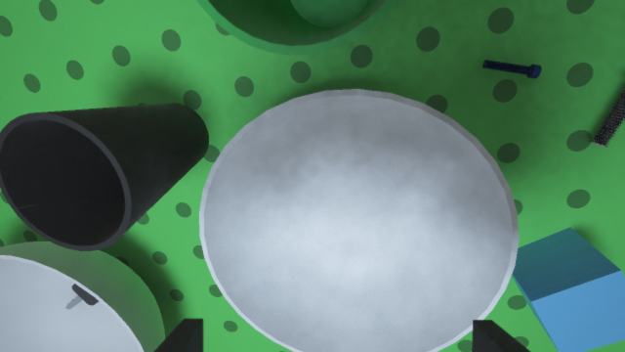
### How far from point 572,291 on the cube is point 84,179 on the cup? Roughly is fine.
roughly 29 centimetres

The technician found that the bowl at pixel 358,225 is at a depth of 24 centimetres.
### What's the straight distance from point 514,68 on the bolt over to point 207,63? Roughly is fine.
roughly 19 centimetres

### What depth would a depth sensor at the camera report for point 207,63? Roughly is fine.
roughly 22 centimetres

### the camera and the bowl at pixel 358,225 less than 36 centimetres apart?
yes

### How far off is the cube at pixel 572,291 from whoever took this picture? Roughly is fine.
roughly 19 centimetres

